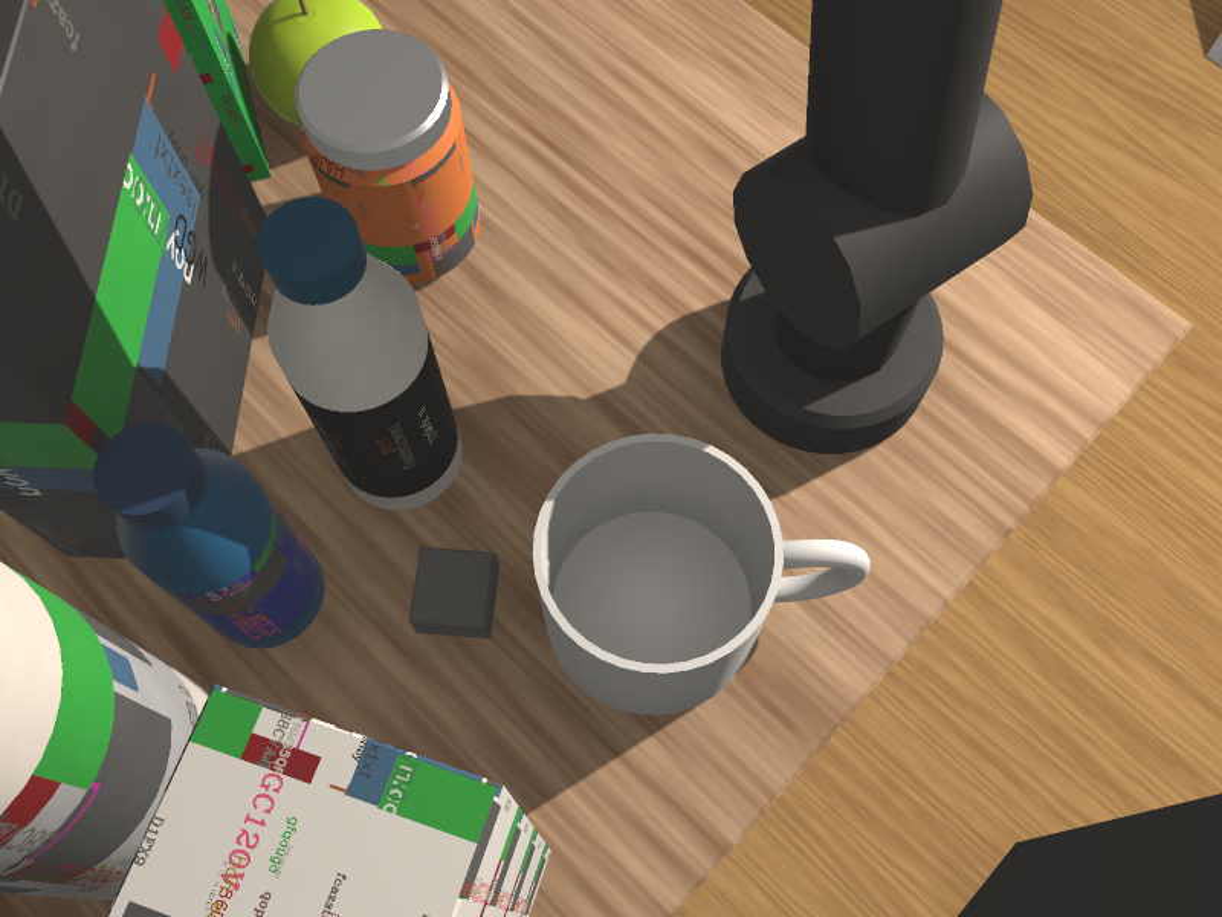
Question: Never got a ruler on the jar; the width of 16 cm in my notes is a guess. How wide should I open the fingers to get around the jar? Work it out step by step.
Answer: Depth ~ 46.7 cm
Endpoints: (318, 180), (463, 132)
Apparent size = sqrt((463 - 318)**2 + (180 - 132)**2) = 153 px
Focal length ~ 1170 px
Physical size = depth * apparent size / focal length = 46.7 * 153 / 1170 = 6.1 cm
